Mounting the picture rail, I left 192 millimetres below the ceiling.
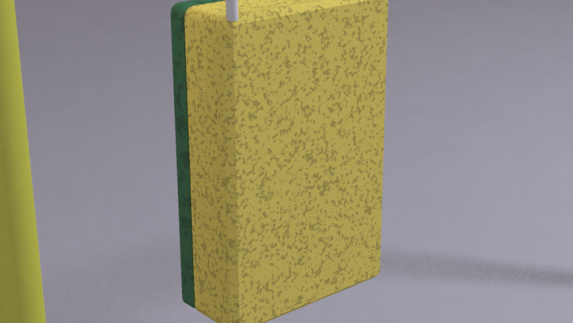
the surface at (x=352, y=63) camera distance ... 312 millimetres
